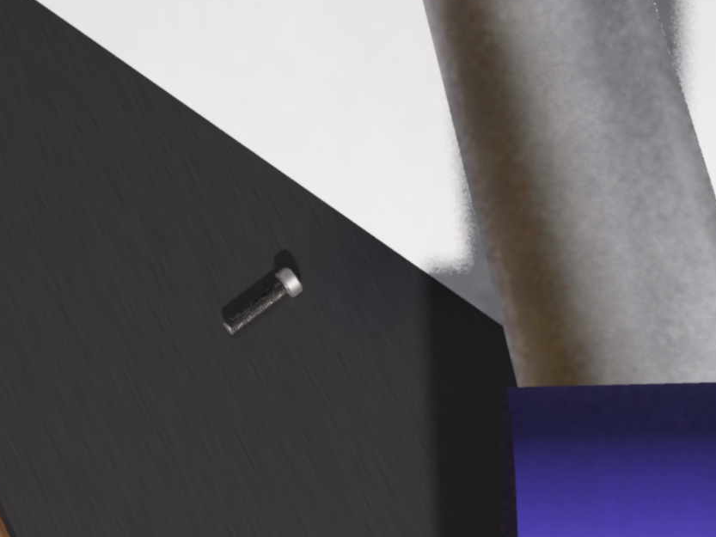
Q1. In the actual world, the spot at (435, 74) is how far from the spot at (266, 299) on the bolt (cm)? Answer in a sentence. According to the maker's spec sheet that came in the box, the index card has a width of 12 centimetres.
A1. Between the spot at (266, 299) on the bolt and the spot at (435, 74), the distance is 10 centimetres.

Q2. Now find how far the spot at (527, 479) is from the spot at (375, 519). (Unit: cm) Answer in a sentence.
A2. Measured point to point, the spot at (375, 519) and the spot at (527, 479) are 36 centimetres apart.

